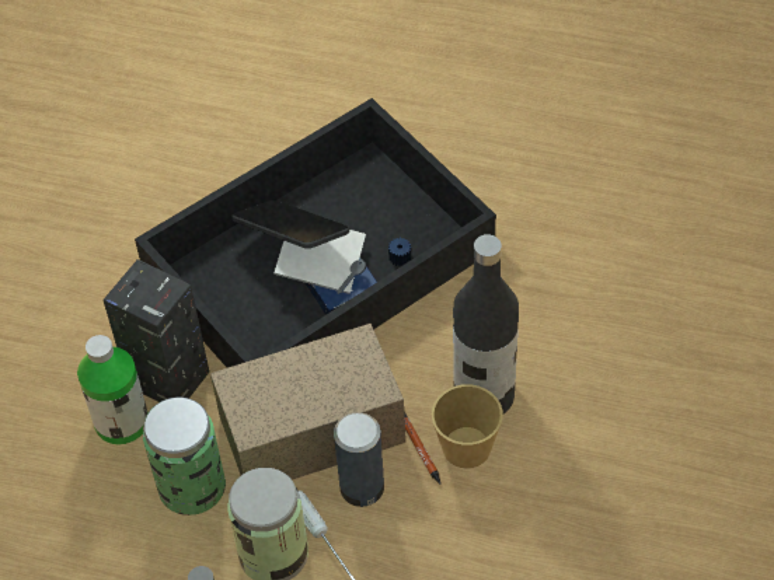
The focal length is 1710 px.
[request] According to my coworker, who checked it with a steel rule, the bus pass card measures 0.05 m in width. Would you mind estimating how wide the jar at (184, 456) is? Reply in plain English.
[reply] The width across the jar at (184, 456) works out to 0.08 m.
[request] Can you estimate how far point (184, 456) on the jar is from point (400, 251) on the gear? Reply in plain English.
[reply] Point (400, 251) on the gear and point (184, 456) on the jar are 0.45 m apart.
